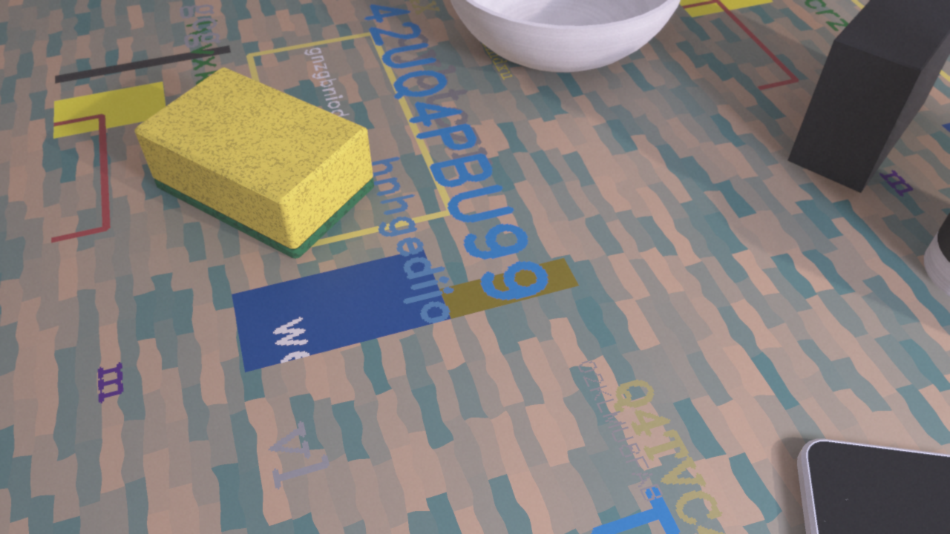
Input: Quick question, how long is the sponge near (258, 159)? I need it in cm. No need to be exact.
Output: 10
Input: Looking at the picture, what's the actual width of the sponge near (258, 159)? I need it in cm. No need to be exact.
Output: 7
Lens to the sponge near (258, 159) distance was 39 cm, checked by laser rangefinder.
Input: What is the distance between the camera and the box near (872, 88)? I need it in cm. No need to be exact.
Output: 40
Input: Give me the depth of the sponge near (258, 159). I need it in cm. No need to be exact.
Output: 39
